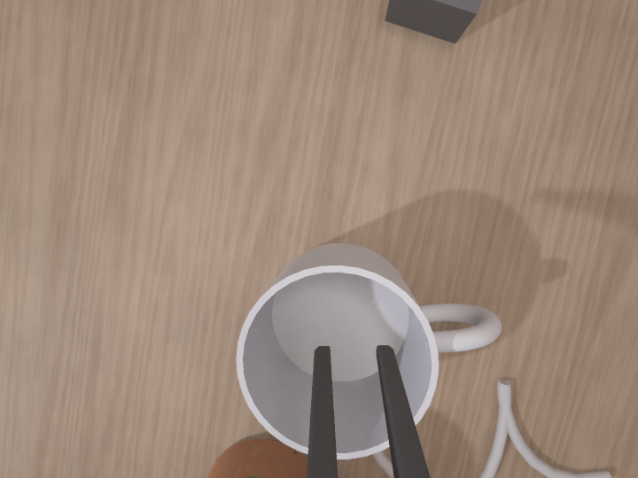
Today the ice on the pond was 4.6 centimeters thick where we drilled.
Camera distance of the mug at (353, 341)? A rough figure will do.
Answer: 26 centimeters
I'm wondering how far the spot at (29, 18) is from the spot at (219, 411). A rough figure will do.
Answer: 27 centimeters
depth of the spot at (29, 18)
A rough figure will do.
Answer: 26 centimeters
